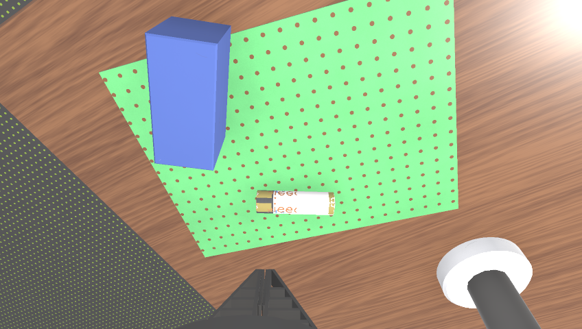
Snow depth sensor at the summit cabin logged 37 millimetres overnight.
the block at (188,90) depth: 219 millimetres
